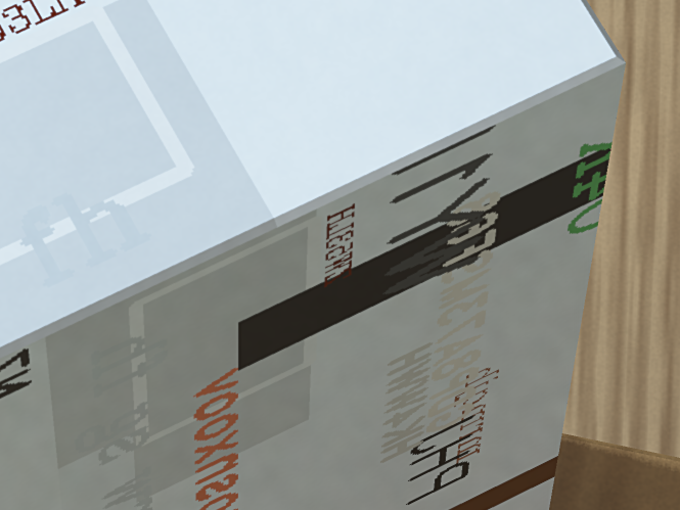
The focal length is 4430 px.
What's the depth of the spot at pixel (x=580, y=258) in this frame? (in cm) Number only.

50.9

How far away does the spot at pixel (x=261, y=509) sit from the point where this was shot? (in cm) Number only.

52.7

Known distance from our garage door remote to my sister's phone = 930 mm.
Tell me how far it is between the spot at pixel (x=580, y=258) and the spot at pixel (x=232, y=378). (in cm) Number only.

4.7

